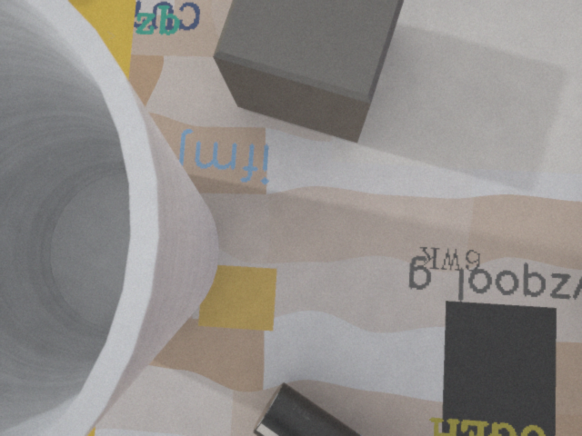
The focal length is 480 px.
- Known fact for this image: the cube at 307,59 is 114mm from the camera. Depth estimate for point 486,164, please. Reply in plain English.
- The camera is 149mm from point 486,164.
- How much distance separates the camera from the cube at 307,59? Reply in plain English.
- The camera is 114mm from the cube at 307,59.
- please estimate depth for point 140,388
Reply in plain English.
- It's 148mm away.
